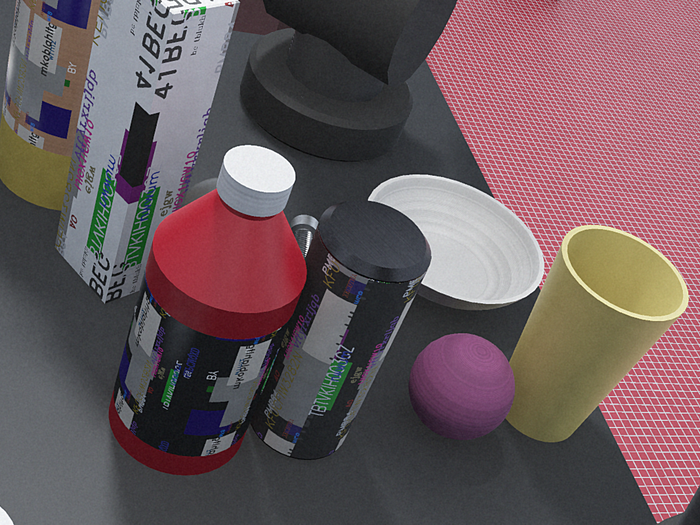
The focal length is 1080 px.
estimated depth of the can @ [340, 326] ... 48cm.
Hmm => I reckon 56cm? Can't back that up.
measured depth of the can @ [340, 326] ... 48cm.
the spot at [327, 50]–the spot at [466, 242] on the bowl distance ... 16cm.
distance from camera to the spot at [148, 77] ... 49cm.
